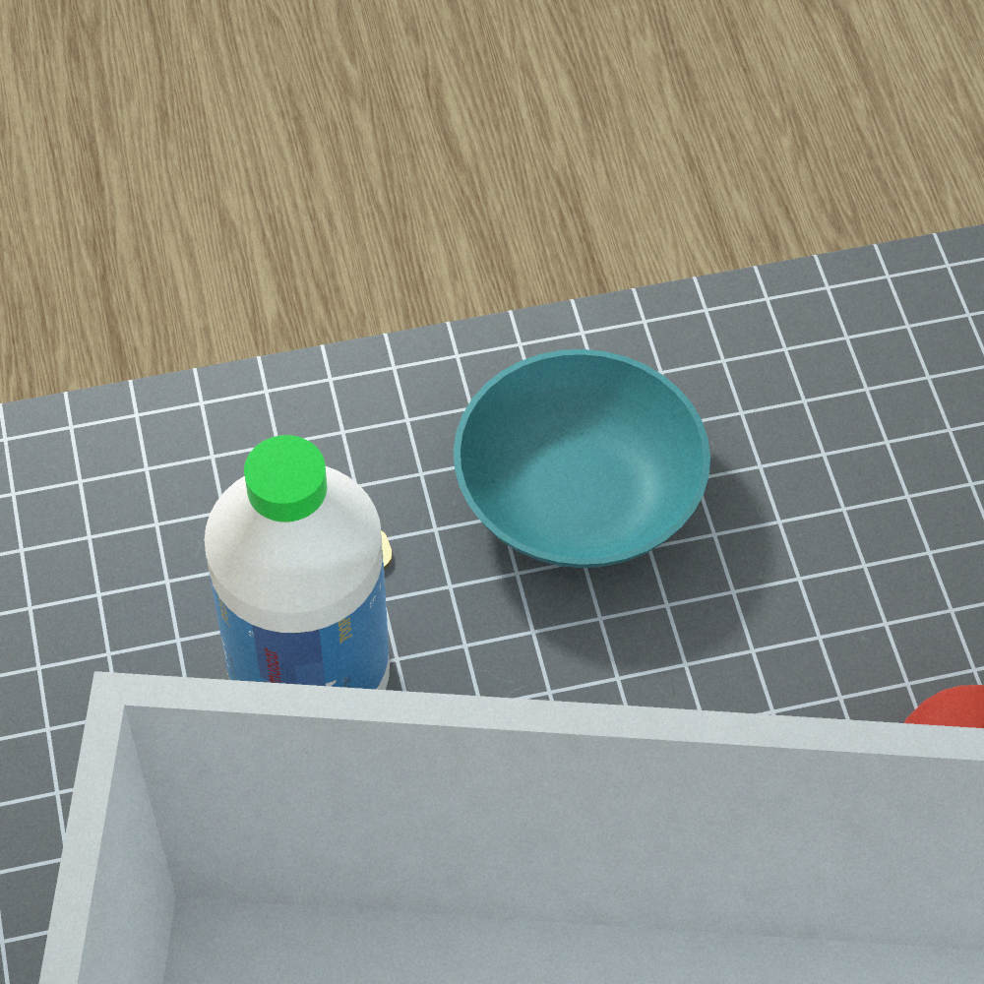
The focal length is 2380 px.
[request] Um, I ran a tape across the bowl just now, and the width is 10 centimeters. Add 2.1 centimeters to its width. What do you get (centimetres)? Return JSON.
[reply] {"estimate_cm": 12.1}
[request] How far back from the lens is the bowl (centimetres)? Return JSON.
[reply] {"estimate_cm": 95.9}
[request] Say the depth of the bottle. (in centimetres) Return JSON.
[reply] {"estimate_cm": 80.6}
